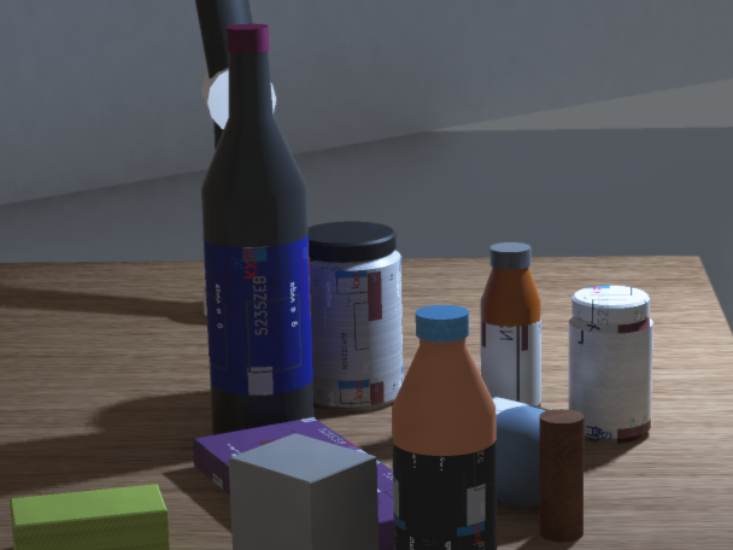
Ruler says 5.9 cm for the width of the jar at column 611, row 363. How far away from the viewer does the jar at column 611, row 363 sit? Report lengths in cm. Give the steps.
Physical size = 5.9 cm, as given
Edge pixels: (568, 364), (651, 365)
Apparent size = √((651 - 568)² + (365 - 364)²) = 83 px
Focal length ≈ 2040 px
Distance = focal length × physical size / apparent size = 2040 × 5.9 / 83 = 145.0 cm
